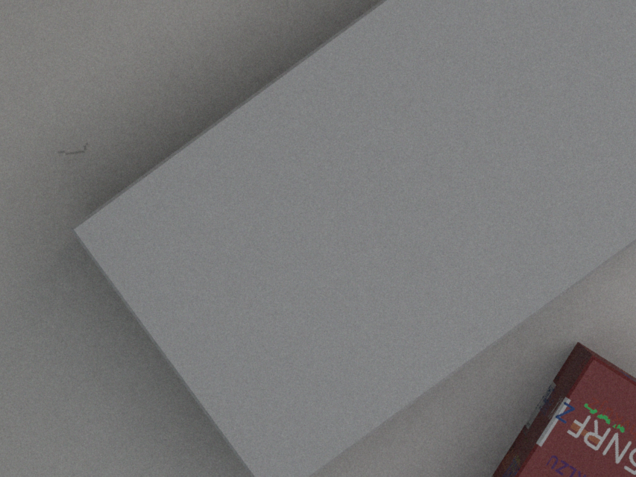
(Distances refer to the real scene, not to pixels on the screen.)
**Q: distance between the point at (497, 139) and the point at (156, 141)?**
Roughly 0.107 m

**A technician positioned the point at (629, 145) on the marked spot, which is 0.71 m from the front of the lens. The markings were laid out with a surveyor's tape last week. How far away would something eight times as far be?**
5.68 m

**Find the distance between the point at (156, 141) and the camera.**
Roughly 0.768 m

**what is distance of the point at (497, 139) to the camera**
Roughly 0.71 m

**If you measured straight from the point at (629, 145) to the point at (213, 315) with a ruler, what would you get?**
Roughly 0.116 m

